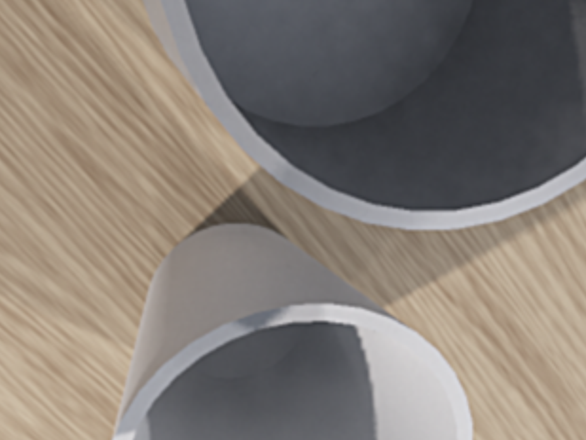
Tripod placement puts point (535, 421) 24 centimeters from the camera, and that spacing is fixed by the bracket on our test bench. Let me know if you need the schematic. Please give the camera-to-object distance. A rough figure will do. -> 24 centimeters
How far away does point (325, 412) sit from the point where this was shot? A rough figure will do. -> 18 centimeters
